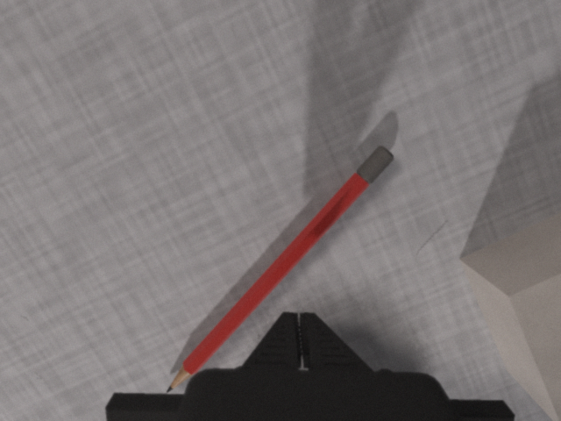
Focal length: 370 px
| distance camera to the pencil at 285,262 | 15.8 centimetres |
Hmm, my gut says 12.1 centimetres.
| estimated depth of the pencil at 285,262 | 15.8 centimetres |
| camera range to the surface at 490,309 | 15.7 centimetres |
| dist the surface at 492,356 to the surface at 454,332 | 2.3 centimetres |
